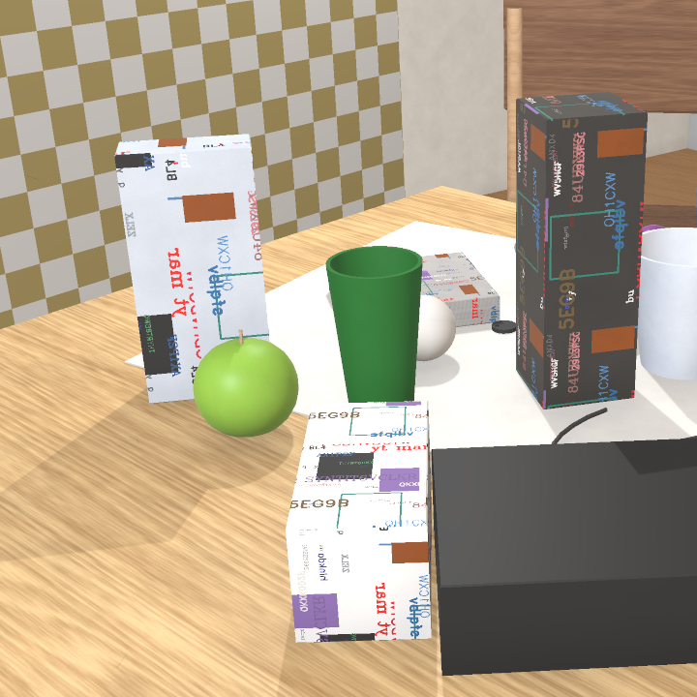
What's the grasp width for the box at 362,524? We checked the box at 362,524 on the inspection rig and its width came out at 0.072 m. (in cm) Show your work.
Real size = 7.2 cm, as given
No estimate is needed, so the answer is 7.2 cm.
